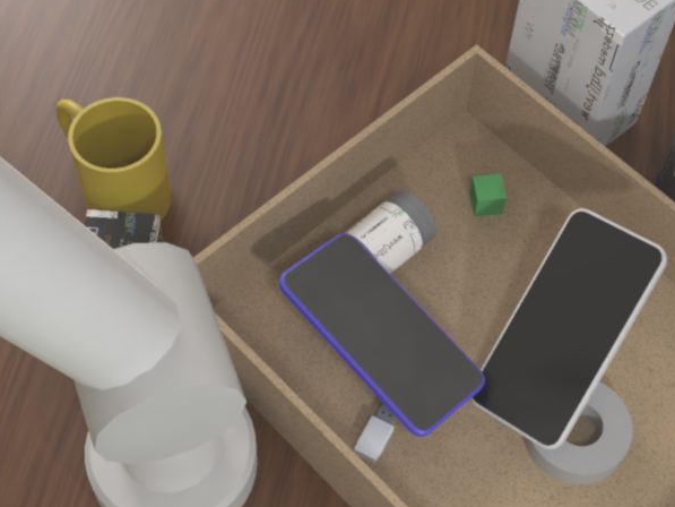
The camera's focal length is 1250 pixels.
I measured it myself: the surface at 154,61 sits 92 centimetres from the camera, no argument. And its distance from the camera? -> 92 centimetres
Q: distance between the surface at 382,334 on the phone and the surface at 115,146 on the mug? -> 23.5 centimetres
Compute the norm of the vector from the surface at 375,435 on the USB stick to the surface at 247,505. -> 8.9 centimetres
